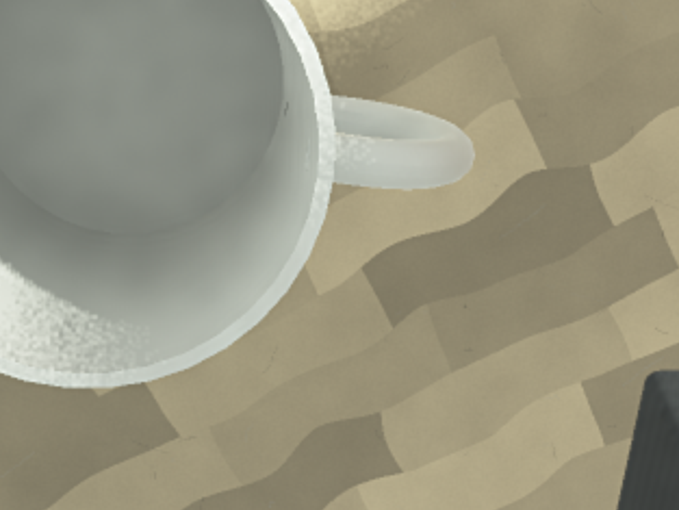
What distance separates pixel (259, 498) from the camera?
345 mm
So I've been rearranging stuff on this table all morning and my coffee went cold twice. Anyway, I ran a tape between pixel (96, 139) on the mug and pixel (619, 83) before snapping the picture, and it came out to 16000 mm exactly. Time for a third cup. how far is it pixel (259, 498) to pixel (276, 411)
29 mm
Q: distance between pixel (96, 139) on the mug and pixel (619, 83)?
Roughly 148 mm. The 16000 mm figure must have the wrong number or unit.
